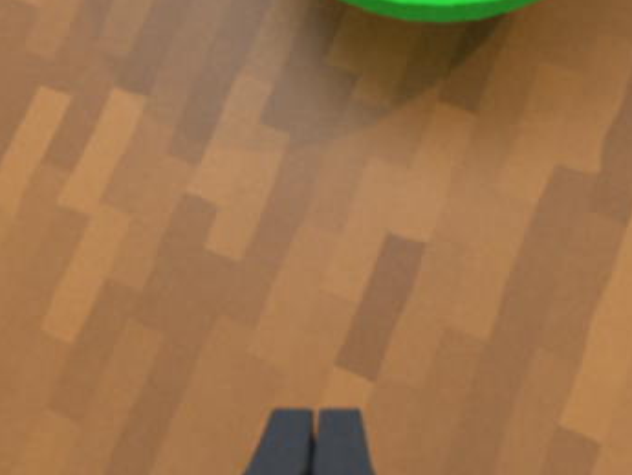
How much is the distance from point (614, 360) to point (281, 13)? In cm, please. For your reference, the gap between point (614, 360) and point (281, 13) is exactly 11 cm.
11
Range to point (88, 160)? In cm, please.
15.2
